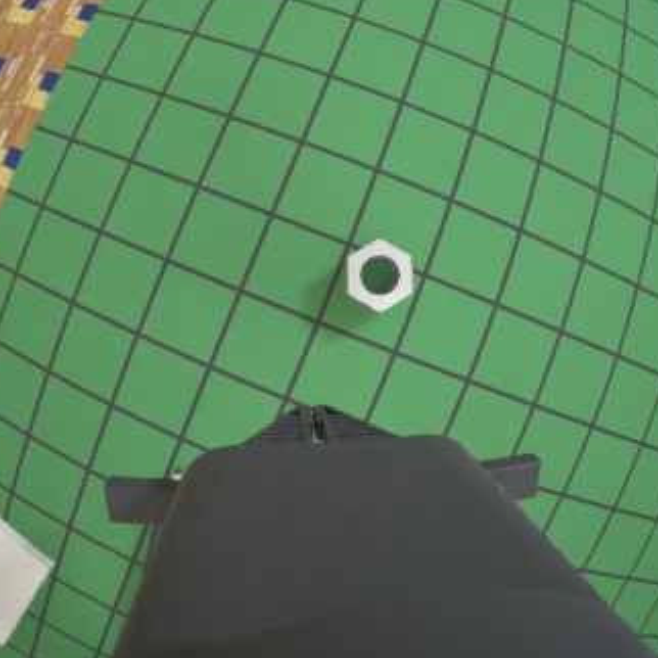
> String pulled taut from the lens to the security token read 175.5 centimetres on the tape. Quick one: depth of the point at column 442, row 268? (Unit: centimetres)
26.8 centimetres, roughly.
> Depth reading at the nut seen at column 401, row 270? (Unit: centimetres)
25 centimetres from the camera.
